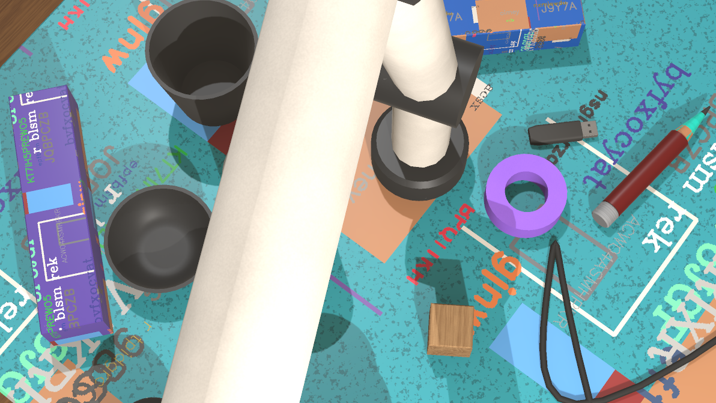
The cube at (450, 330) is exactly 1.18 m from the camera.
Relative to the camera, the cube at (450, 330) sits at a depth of 1.18 m.
